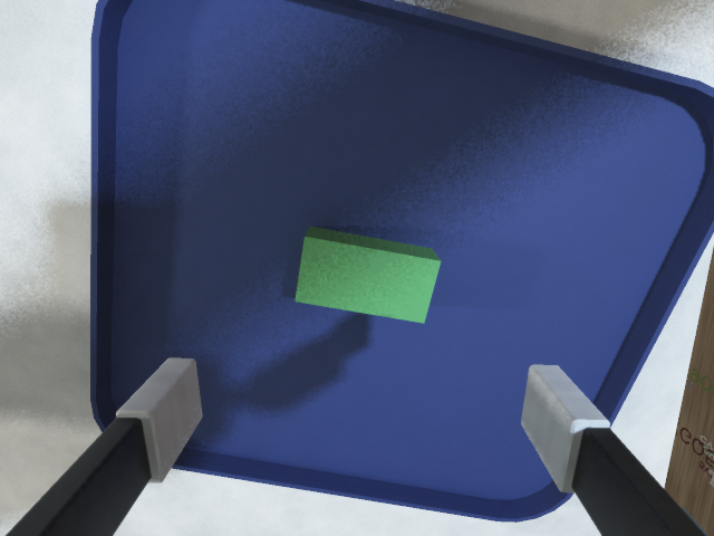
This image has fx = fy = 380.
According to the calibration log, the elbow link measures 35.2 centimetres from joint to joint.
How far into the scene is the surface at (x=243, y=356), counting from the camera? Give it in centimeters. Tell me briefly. Close to 22.1 centimetres.
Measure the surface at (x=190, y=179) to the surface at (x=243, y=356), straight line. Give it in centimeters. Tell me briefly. It comes to 10.1 centimetres.
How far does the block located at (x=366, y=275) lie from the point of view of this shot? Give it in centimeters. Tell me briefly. 18.2 centimetres from the camera.
